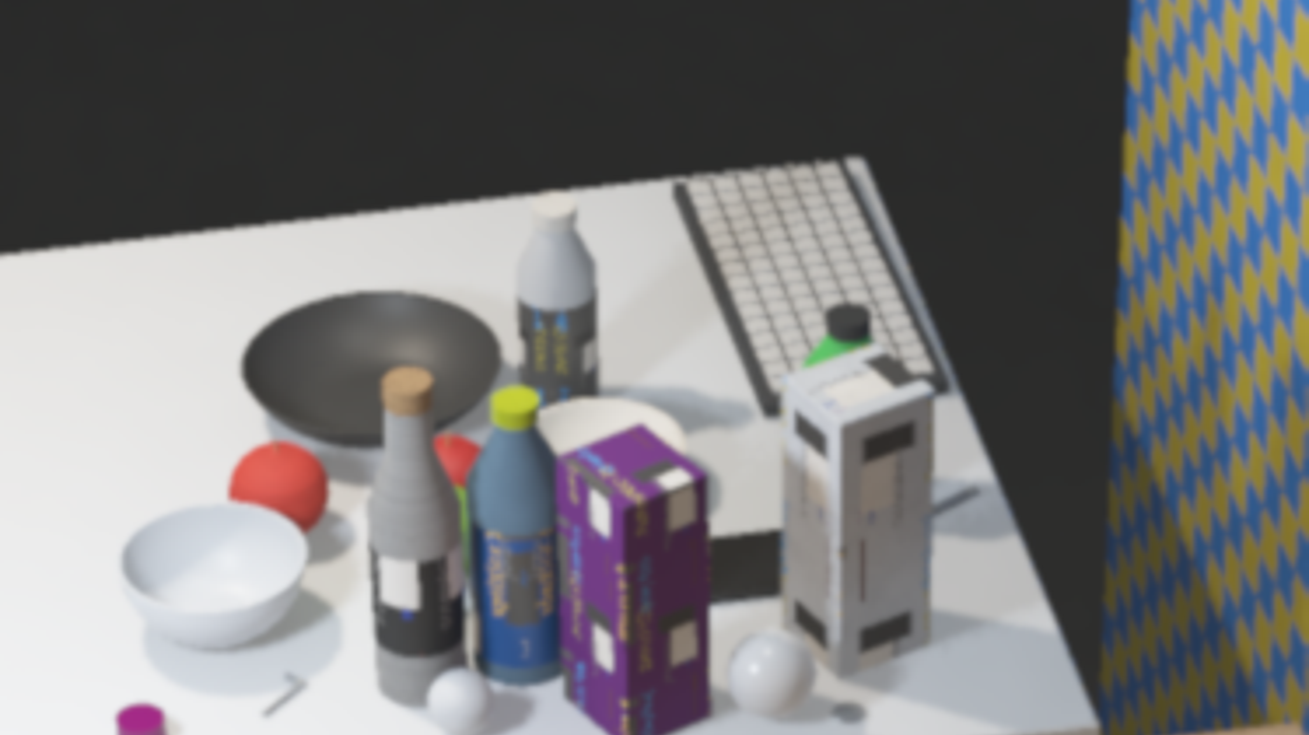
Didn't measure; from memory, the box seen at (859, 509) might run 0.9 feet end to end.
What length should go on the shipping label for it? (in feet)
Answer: 0.7 feet.
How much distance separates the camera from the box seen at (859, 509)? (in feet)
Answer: 10.7 feet.
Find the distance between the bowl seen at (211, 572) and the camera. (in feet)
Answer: 11.3 feet.
